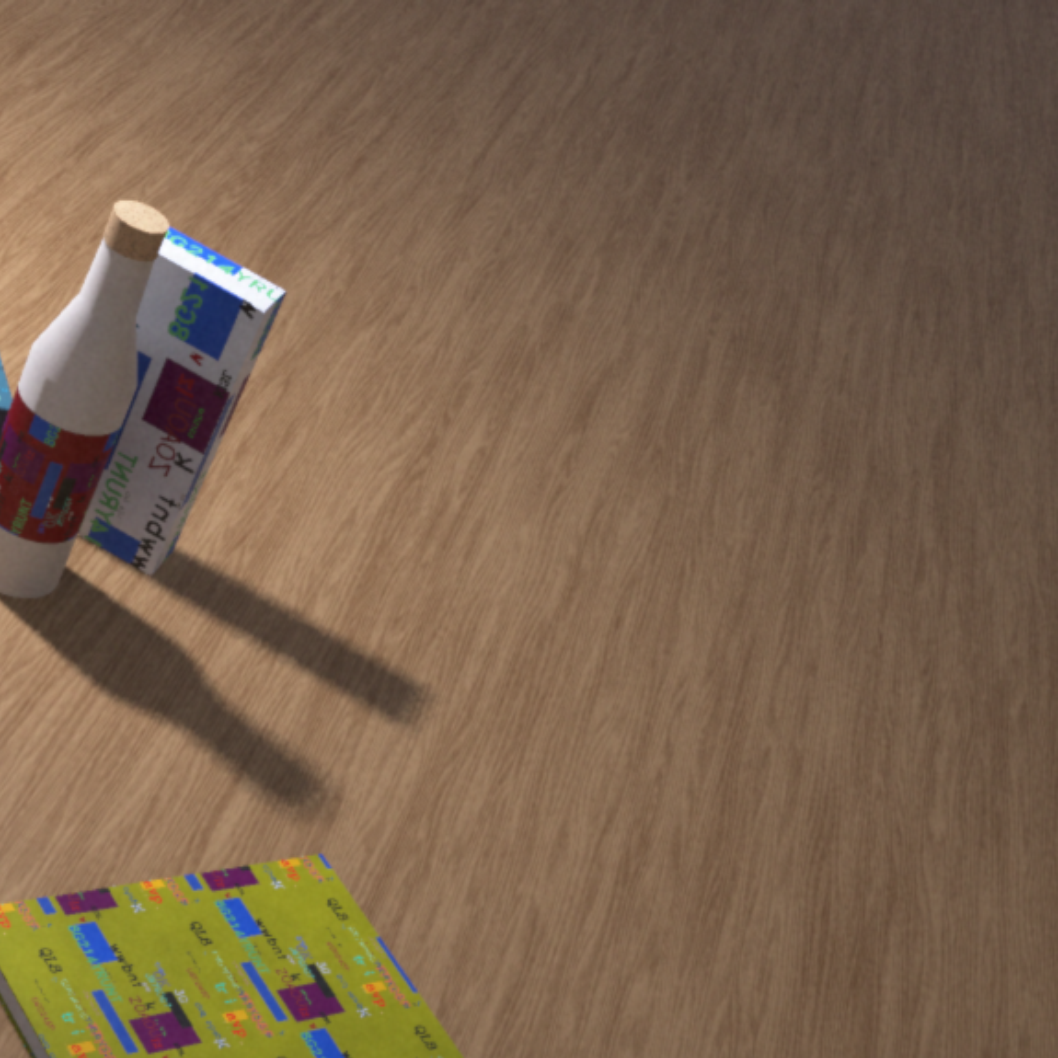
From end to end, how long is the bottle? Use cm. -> about 23.5 cm
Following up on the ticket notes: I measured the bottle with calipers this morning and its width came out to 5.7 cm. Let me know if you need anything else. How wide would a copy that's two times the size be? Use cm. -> 11.4 cm
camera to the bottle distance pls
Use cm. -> about 113.7 cm
